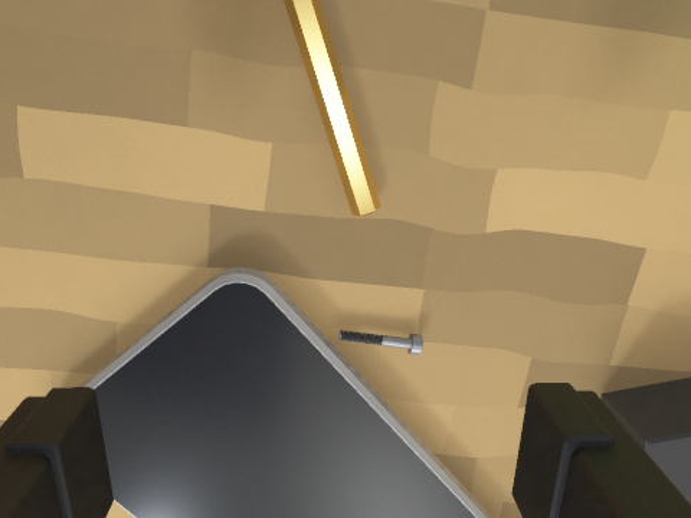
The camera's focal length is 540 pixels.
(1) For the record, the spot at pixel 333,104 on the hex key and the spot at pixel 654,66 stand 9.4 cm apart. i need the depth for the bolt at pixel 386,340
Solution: About 17.3 cm
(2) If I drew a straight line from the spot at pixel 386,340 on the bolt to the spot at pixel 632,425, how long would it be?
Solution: About 8.3 cm
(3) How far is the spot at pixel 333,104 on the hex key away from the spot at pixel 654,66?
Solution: 9.4 cm
